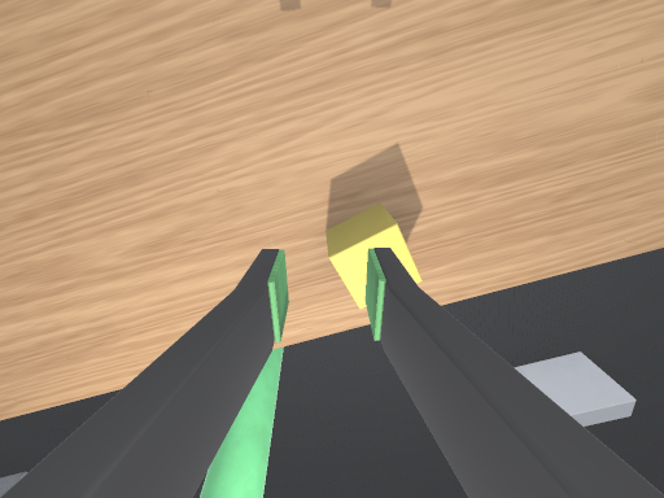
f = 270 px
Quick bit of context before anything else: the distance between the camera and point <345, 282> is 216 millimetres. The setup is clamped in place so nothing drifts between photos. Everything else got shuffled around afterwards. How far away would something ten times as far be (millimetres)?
That comes to 2160 millimetres.
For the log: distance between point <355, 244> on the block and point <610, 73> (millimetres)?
In the real scene, point <355, 244> on the block and point <610, 73> are separated by 246 millimetres, point to point.
